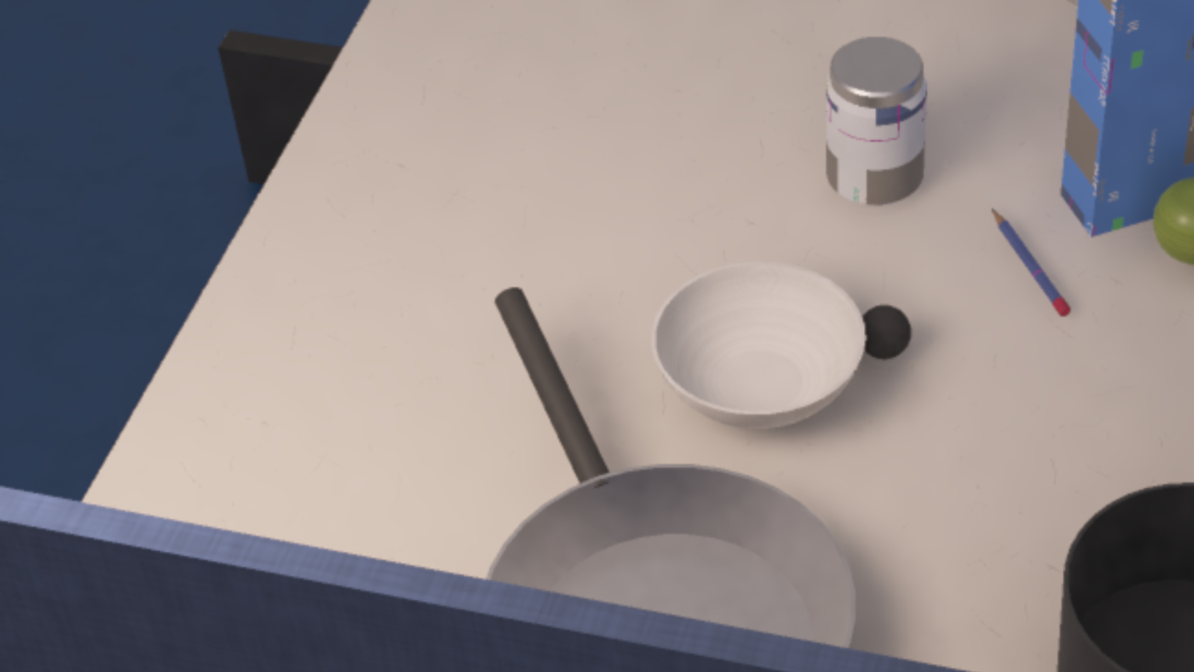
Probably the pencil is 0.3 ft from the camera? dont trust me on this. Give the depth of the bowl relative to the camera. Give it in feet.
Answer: Approx. 5.9 ft.
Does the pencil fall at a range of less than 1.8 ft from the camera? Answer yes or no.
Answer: No.
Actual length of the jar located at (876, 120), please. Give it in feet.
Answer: Approx. 0.4 ft.
